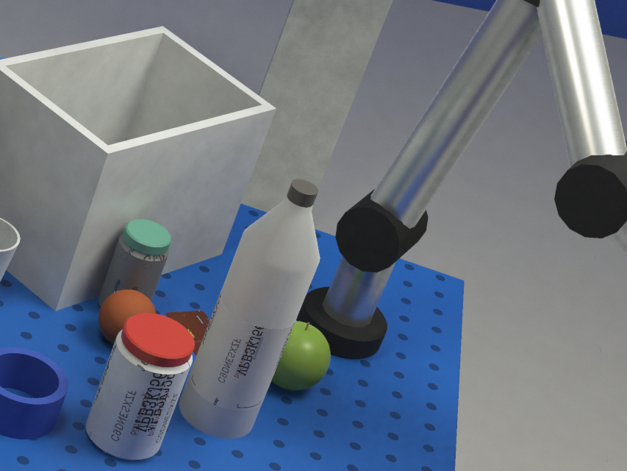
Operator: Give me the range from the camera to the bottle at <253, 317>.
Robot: 2.26 meters
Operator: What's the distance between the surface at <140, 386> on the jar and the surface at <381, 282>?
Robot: 0.44 meters
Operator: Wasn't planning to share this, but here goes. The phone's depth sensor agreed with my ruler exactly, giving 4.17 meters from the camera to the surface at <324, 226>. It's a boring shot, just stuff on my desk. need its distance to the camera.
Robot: 4.17 meters
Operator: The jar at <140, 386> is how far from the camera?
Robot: 2.2 meters
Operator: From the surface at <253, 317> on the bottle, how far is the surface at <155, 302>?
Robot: 0.3 meters
